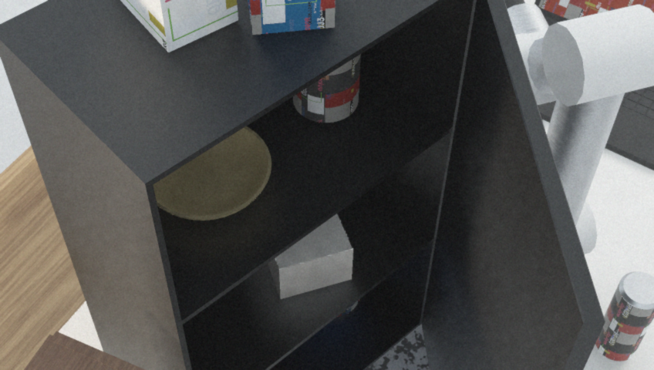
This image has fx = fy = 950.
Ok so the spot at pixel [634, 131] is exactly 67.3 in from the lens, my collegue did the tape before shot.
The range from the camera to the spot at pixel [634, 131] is 67.3 in.
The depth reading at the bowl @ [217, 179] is 41.6 in.
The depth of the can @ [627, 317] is 52.6 in.
